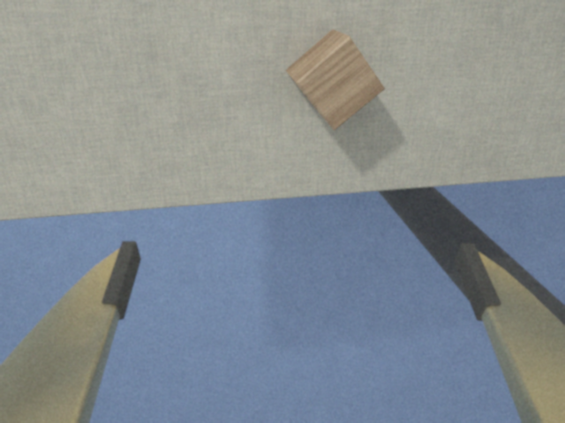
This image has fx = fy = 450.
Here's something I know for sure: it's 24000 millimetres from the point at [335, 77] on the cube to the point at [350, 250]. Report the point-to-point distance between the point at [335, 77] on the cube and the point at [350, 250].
That 24000 millimetres doesn't fit this picture. I'd estimate 906 millimetres.
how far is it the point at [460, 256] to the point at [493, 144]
roughly 279 millimetres
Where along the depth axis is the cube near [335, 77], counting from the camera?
roughly 296 millimetres
